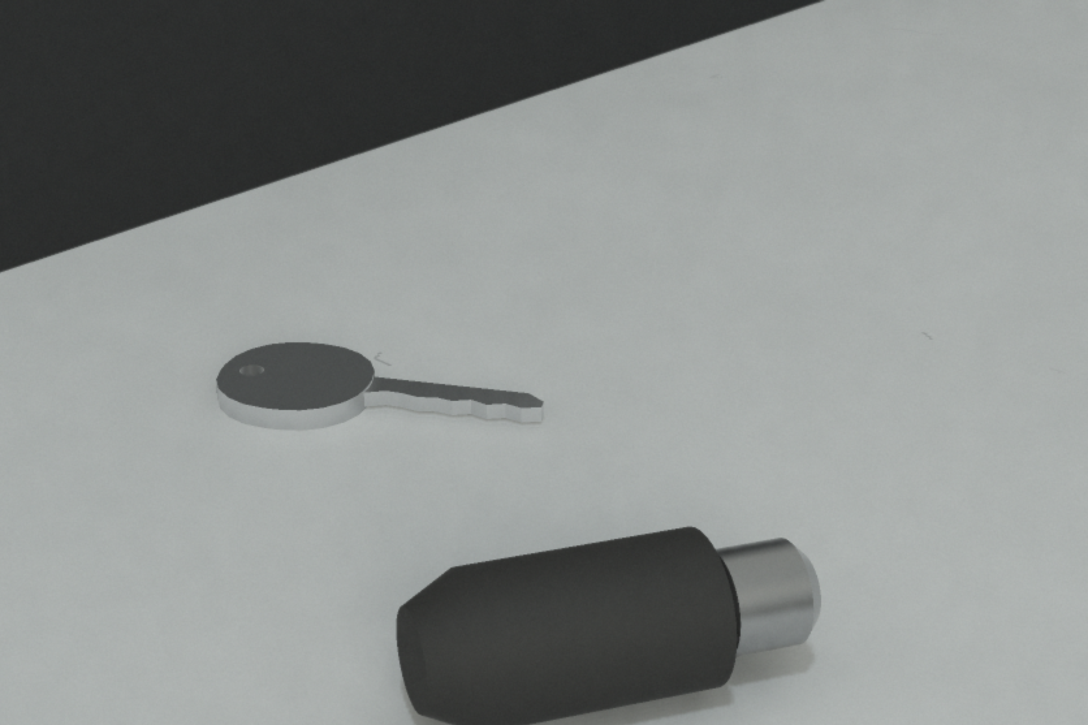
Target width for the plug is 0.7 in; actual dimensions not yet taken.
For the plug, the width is 0.8 in.
